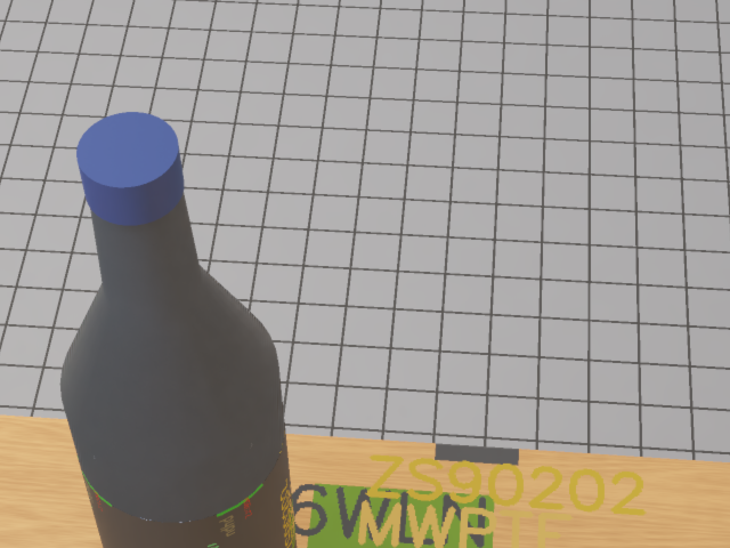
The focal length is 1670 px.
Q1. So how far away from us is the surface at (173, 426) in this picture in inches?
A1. It's 21.6 in away.

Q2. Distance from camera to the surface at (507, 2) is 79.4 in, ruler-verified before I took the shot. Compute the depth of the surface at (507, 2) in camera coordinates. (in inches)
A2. It's 79.4 in.

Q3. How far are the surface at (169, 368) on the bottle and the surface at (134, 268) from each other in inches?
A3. I get 1.7 in.

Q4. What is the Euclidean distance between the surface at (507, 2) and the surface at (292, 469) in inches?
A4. Straight line: 52.3 in.

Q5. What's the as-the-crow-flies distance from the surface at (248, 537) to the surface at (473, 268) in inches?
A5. I get 46.1 in.

